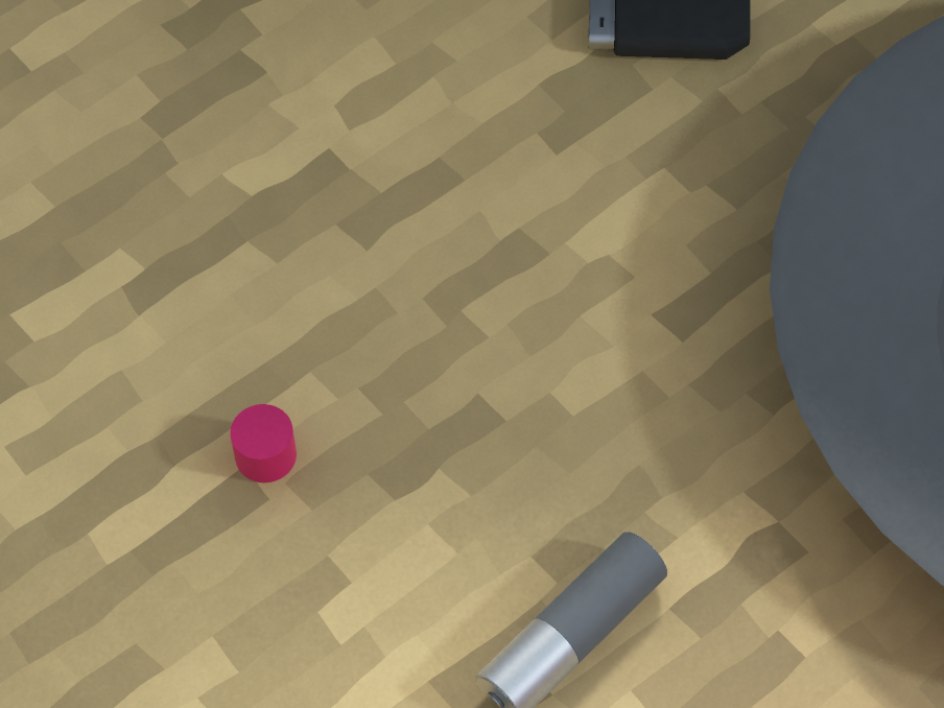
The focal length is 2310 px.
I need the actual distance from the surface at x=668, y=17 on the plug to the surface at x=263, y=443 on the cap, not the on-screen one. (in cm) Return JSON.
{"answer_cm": 16.6}
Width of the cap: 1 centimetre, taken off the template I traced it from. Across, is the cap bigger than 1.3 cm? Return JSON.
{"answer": false}
